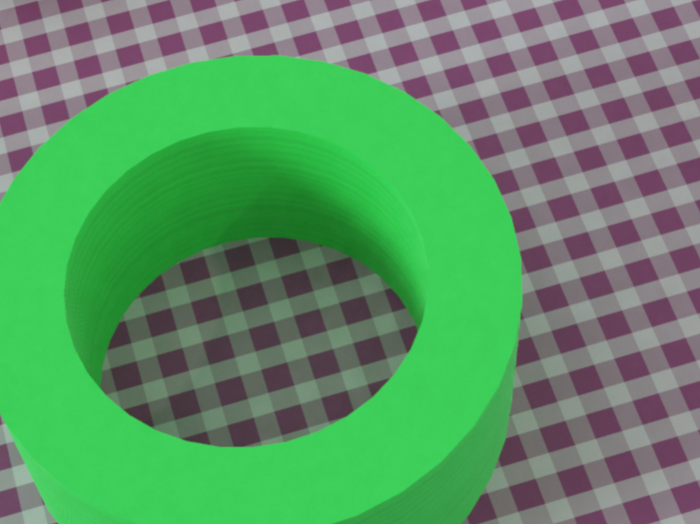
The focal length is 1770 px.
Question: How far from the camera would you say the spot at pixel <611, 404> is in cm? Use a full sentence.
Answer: Measured from the camera, the spot at pixel <611, 404> is 40 cm away.

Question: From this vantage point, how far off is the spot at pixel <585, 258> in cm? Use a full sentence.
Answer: Along the camera's viewing axis, the spot at pixel <585, 258> is 42 cm out.

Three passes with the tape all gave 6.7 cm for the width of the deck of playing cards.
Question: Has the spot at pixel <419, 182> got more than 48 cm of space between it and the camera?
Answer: no

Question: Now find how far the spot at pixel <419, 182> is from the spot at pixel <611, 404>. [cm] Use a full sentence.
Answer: Measured in 3D, the distance from the spot at pixel <611, 404> to the spot at pixel <419, 182> is 7 cm.

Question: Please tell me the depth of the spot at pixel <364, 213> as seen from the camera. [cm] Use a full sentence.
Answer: The range from the camera to the spot at pixel <364, 213> is 40 cm.

